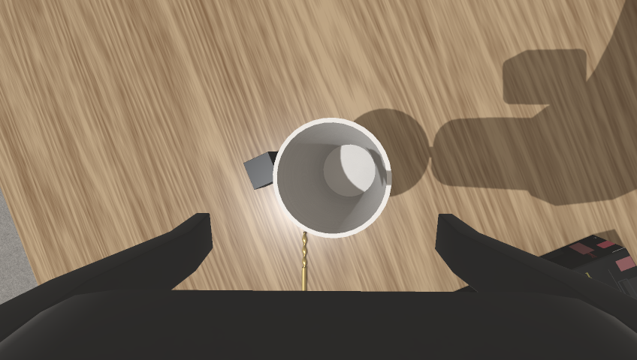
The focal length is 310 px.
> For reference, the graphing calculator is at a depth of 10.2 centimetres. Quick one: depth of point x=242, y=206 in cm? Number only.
32.4
